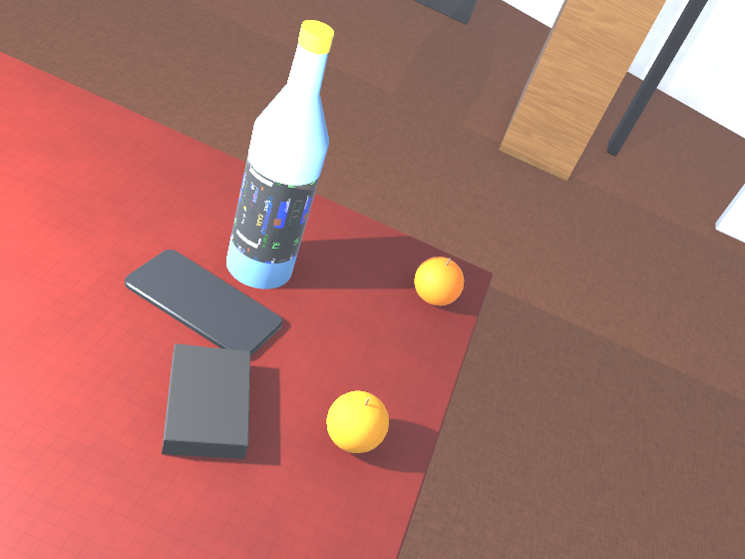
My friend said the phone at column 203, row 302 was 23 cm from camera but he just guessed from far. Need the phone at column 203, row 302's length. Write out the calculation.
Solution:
Distance from the camera ≈ 82.9 cm
Edges: (143, 264), (265, 341)
Size in the image = √((265 − 143)² + (341 − 264)²) = 144 px
Focal length ≈ 780 px
Physical size = distance from the camera × size in the image / focal length = 82.9 × 144 / 780 = 15.3 cm
